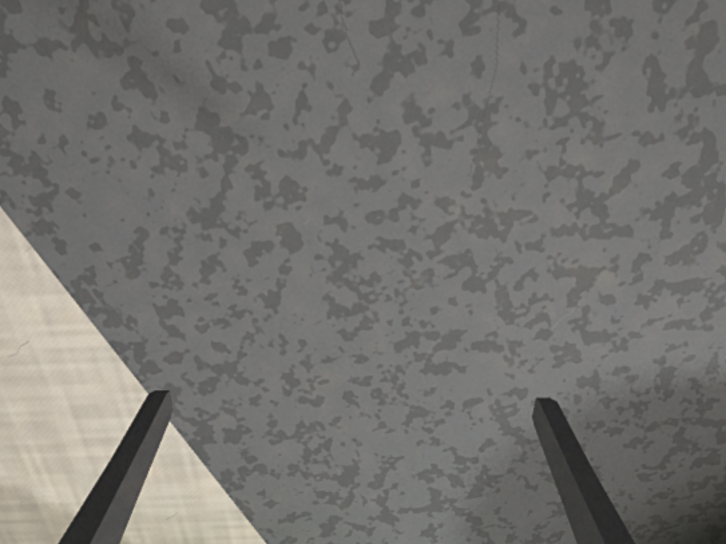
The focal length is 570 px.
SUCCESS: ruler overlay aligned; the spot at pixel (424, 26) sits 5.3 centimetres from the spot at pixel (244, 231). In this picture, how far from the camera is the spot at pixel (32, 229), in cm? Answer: 11.8 centimetres
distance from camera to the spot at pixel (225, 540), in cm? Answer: 16.4 centimetres
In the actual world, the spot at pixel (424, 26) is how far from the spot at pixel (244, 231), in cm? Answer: 5.3 centimetres
